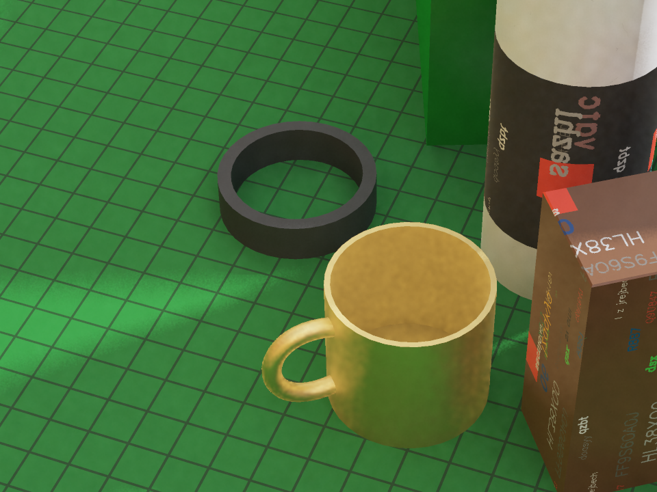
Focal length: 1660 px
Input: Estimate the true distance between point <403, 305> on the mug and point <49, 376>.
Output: 19.2 cm.
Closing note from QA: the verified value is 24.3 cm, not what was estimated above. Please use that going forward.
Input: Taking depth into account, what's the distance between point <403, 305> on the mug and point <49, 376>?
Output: 24.3 cm.
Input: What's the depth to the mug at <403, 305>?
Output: 112.7 cm.
